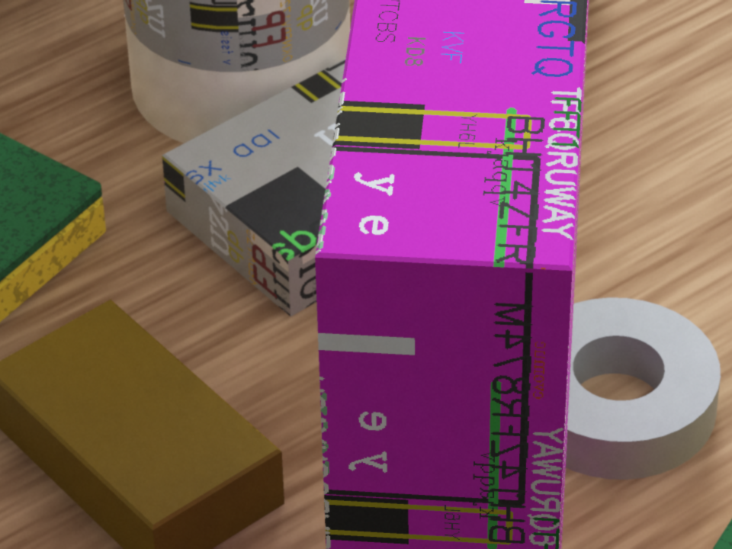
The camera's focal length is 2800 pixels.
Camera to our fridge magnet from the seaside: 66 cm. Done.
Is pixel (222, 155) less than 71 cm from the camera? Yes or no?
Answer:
No.
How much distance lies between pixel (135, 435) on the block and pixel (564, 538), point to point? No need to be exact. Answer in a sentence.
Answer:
It comes to 15 cm.
